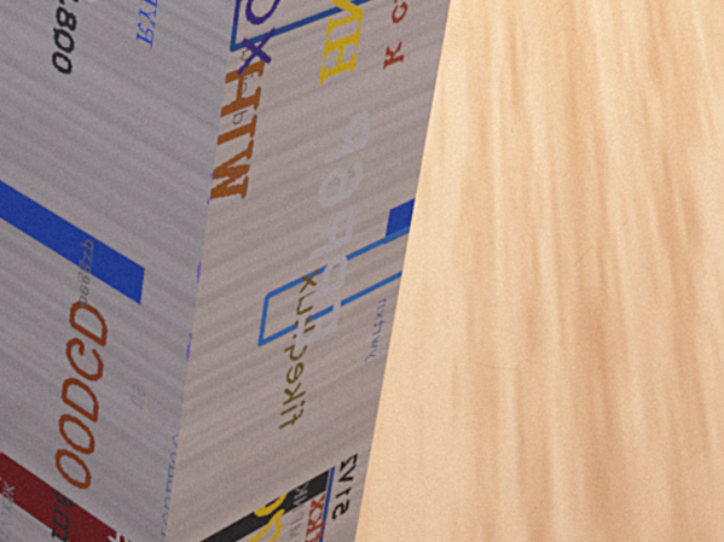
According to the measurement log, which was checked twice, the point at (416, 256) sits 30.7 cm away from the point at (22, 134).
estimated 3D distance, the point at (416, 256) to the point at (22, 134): 30.7 cm.
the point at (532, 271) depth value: 84.7 cm.
